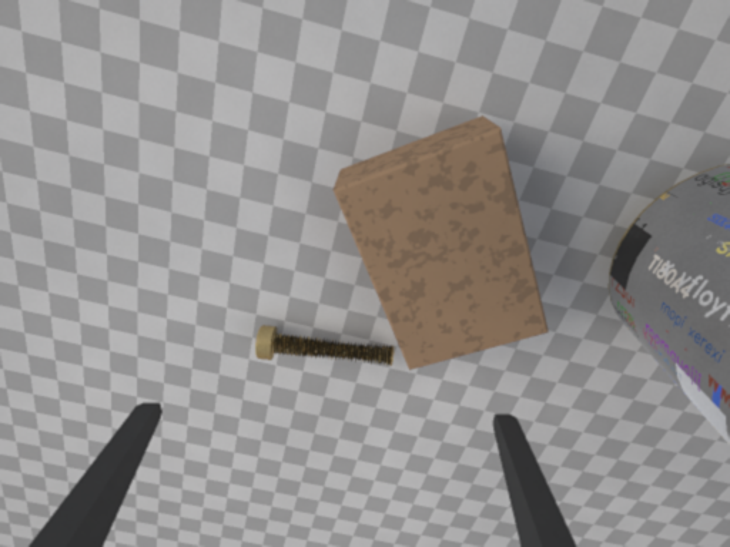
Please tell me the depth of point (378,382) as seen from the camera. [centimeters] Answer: About 17.4cm.
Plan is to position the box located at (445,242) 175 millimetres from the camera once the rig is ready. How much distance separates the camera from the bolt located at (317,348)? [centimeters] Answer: About 15.7cm.
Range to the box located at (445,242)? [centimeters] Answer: About 12cm.
